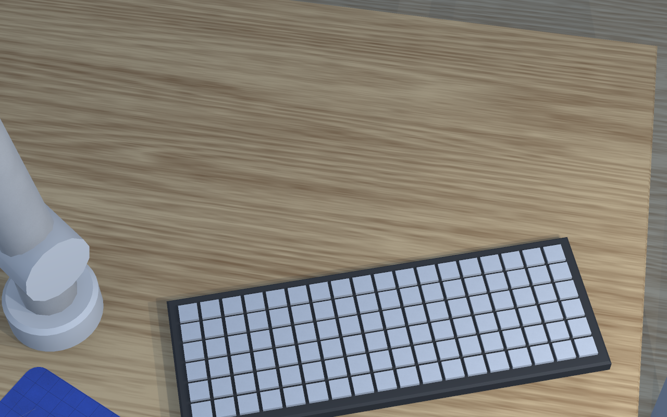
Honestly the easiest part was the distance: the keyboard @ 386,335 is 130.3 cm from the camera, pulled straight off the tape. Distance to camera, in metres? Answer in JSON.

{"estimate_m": 1.303}

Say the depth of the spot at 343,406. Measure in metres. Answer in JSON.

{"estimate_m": 1.257}

